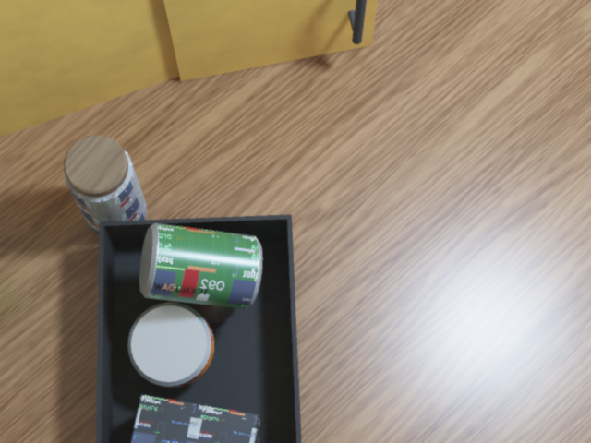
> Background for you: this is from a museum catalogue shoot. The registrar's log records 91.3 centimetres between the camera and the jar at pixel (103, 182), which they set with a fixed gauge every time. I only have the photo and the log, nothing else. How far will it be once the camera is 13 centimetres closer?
Going by the figure you gave, it's 78.3 centimetres.
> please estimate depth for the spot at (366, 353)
The depth is 99 centimetres.
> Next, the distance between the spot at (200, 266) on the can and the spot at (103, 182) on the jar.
I get 10.7 centimetres.
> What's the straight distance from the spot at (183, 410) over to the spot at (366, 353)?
Straight line: 17.7 centimetres.
